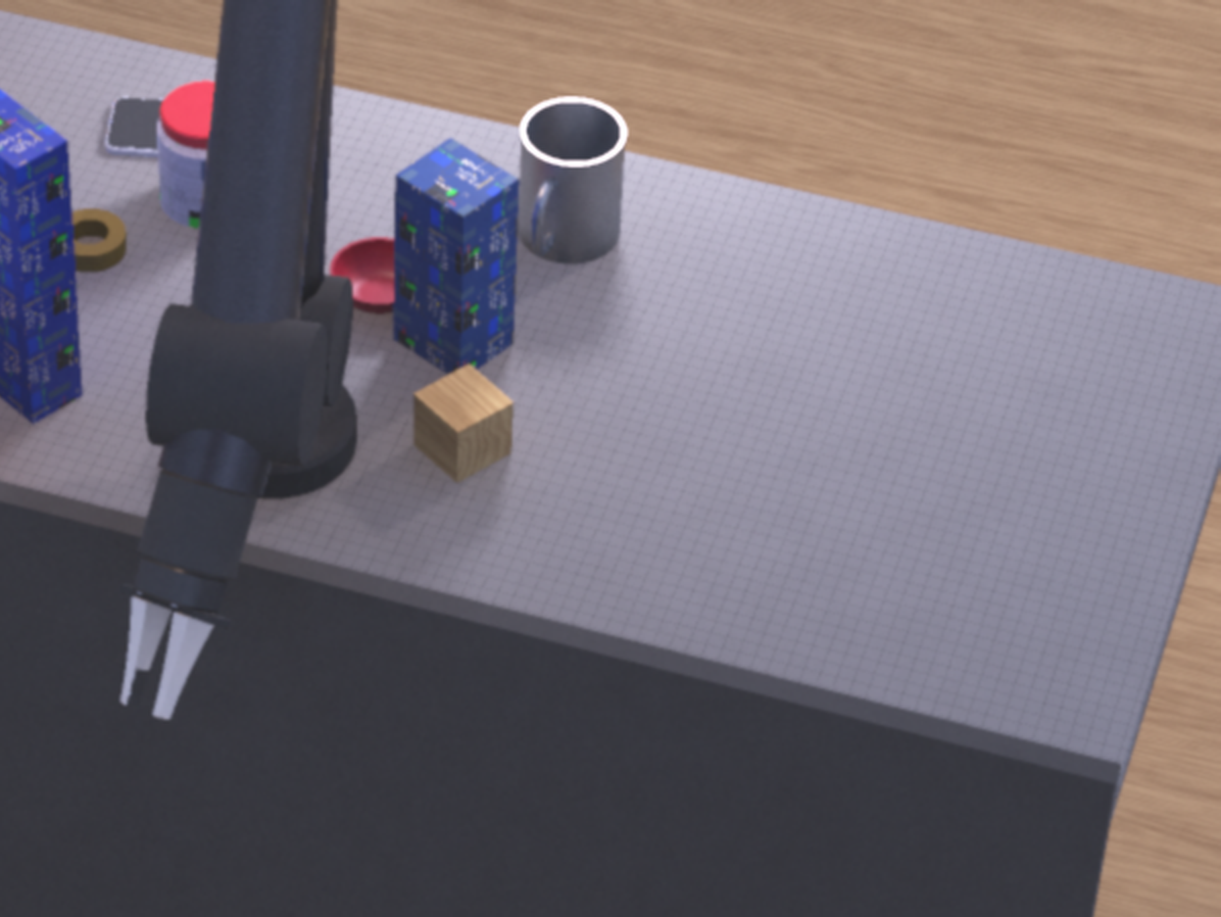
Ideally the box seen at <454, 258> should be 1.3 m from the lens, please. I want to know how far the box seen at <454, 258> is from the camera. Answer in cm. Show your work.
Real size ≈ 9.6 cm
Edge pixels: (395, 256), (515, 256)
Apparent size = 515 − 395 = 120 px
Focal length ≈ 4440 px
Distance from the camera = focal length × real size / apparent size = 4440 × 9.6 / 120 = 355.2 cm
